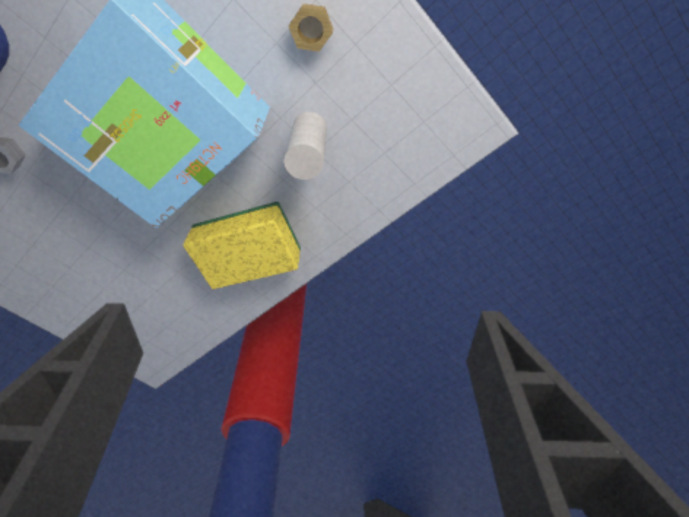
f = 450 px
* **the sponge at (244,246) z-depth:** 380 mm
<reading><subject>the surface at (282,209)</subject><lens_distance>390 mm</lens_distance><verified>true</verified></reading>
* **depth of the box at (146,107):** 276 mm
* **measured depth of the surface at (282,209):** 390 mm
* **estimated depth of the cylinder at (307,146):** 292 mm
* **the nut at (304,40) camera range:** 291 mm
